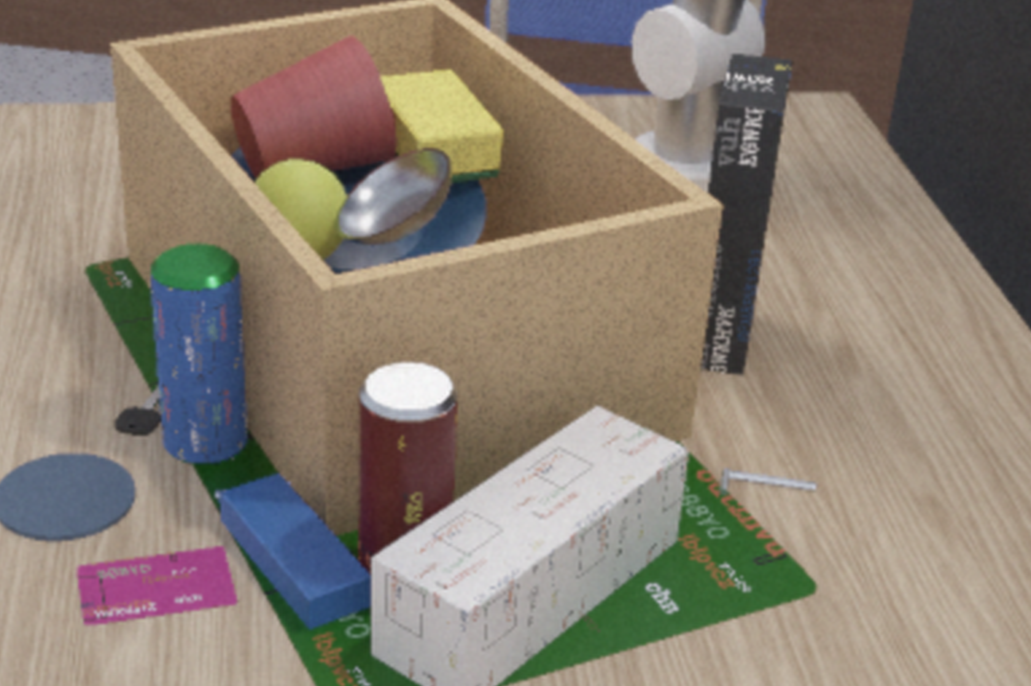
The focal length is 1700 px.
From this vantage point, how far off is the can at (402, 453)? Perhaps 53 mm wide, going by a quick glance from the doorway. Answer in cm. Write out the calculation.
True span: about 5.1 cm
Edges: (359, 468), (453, 468)
Apparent span = 453 - 359 = 94 px
Depth = focal length * true span / apparent span = 1700 * 5.1 / 94 = 92.2 cm
